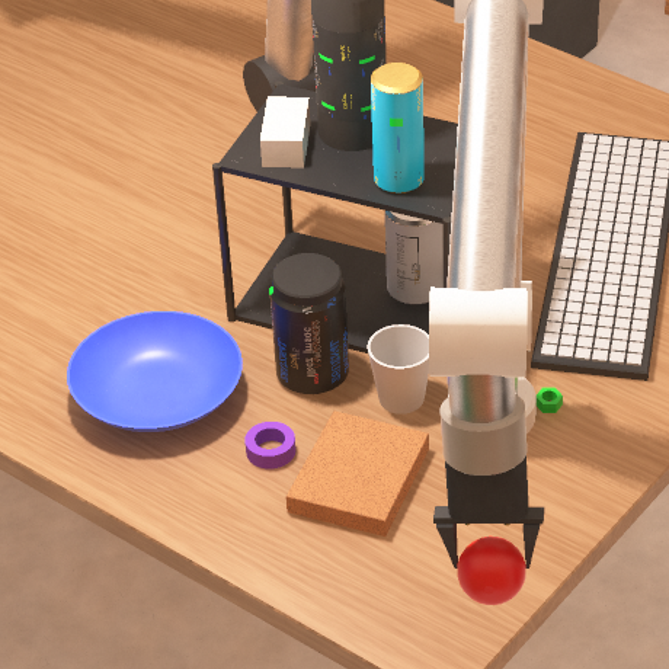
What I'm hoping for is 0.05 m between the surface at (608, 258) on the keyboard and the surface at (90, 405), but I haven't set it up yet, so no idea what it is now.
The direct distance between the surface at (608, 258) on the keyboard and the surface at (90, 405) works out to 0.62 m.
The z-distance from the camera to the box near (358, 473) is 2.16 m.
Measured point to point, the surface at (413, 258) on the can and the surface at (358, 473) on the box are 0.29 m apart.
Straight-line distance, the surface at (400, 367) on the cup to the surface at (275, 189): 0.44 m.
